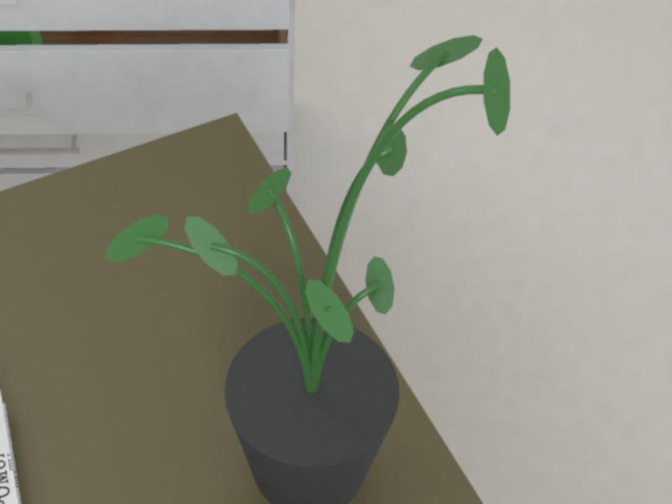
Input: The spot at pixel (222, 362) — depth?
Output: 871 millimeters
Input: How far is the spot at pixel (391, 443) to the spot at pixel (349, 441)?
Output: 109 millimeters
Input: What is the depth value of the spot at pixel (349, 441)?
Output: 733 millimeters
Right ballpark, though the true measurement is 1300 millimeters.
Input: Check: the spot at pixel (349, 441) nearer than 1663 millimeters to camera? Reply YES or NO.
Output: YES
